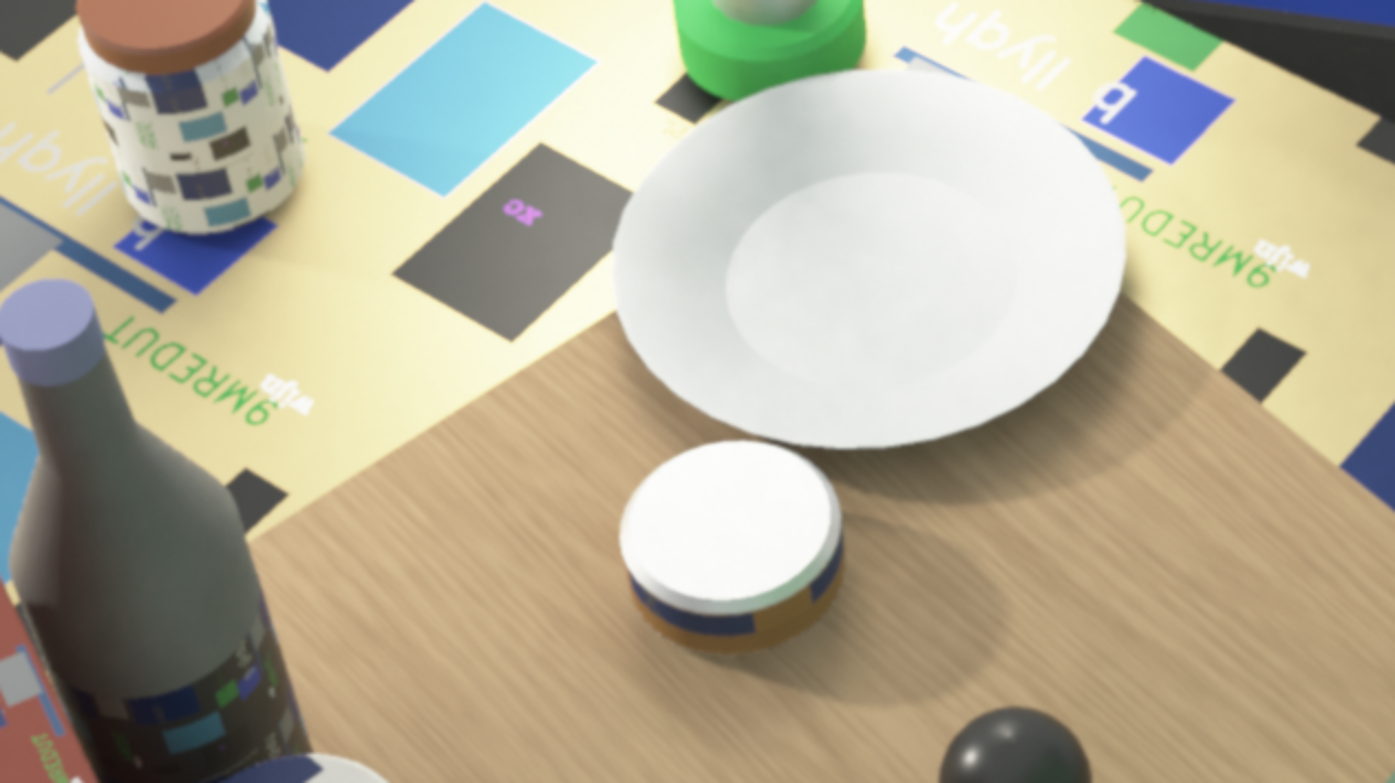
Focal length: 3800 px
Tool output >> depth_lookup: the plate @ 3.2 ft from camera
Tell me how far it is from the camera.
3.2 ft
